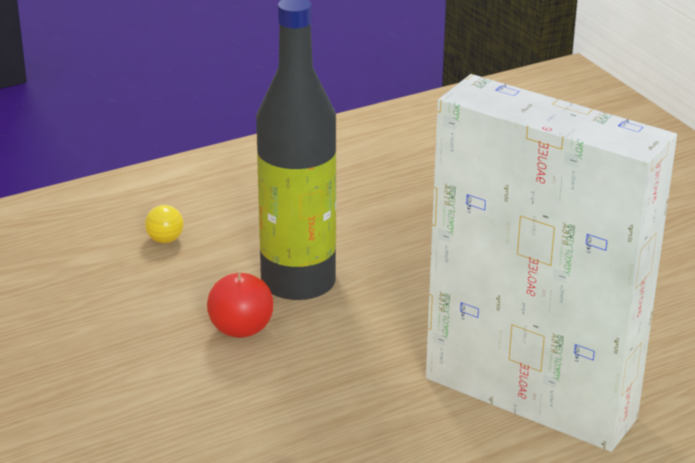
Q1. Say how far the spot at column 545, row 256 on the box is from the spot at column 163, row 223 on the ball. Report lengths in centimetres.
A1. 47 cm

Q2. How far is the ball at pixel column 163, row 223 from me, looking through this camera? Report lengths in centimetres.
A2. 159 cm

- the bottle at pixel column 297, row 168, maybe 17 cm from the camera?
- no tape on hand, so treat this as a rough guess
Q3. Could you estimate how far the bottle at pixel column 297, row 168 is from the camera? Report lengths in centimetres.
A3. 145 cm

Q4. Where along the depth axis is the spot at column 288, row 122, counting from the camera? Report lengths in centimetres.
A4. 143 cm

